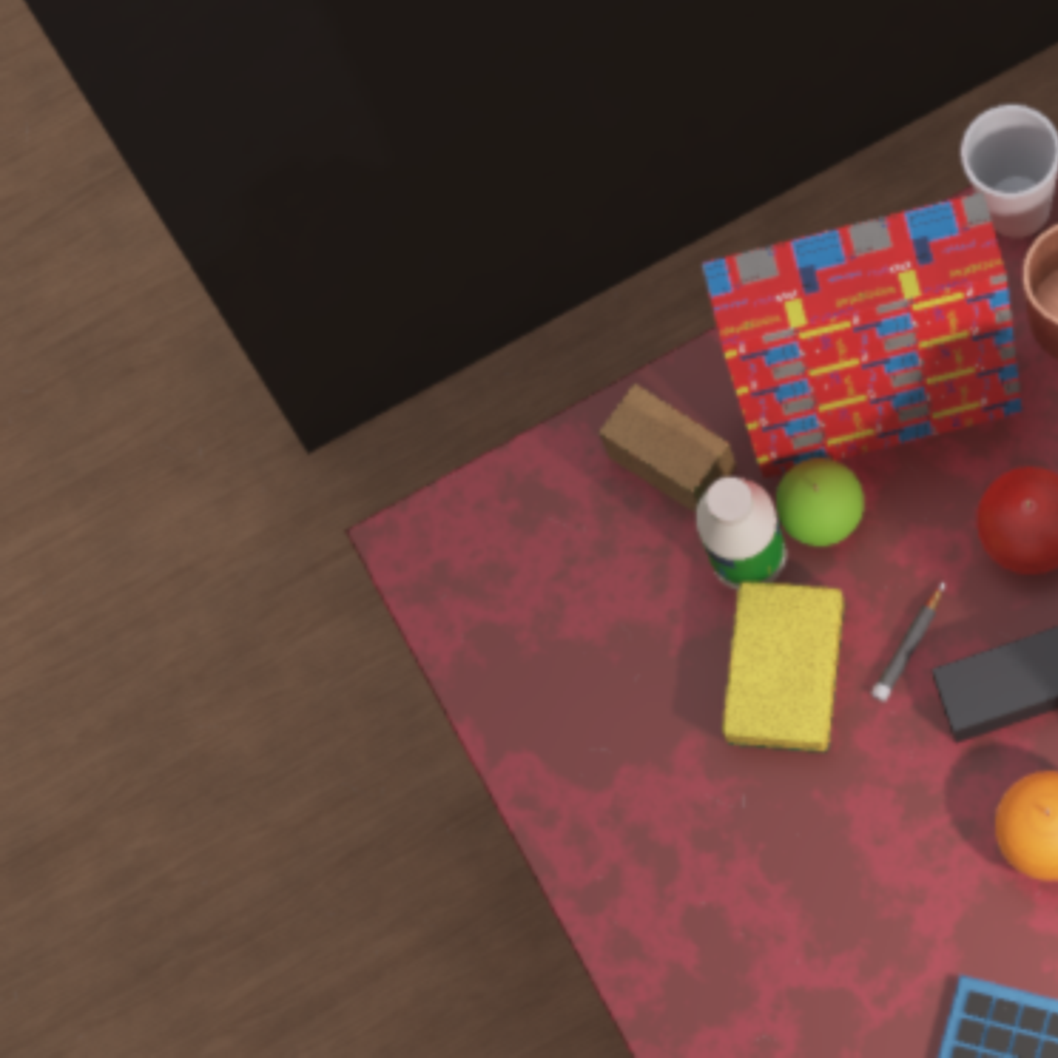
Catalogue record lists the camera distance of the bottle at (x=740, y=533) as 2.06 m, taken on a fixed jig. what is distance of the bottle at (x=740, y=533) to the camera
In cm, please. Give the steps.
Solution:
Distance from the camera: about 206.0 cm (as stated)
So the depth is 206.0 cm.
